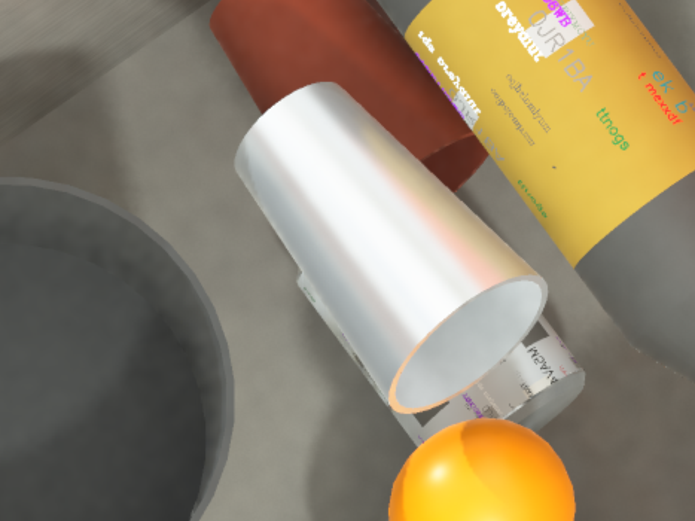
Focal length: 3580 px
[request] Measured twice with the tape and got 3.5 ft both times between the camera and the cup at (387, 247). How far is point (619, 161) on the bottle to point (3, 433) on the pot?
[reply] 0.7 ft
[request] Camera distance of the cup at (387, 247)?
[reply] 3.5 ft
